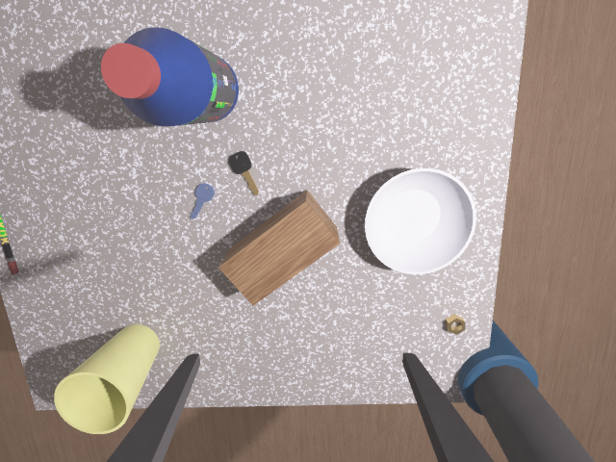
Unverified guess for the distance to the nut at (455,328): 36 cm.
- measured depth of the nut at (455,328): 46 cm
